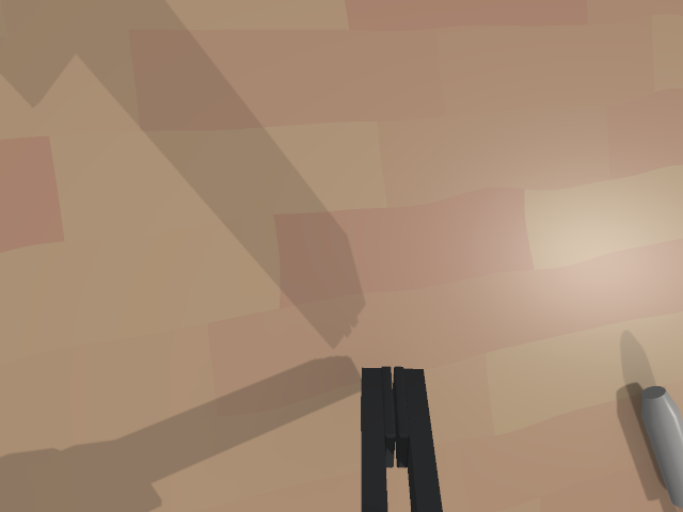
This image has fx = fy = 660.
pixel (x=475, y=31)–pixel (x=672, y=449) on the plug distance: 5.2 in
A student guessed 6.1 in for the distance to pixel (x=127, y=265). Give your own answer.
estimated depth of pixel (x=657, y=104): 7.6 in
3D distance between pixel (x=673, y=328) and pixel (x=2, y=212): 7.4 in
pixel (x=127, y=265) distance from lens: 5.7 in
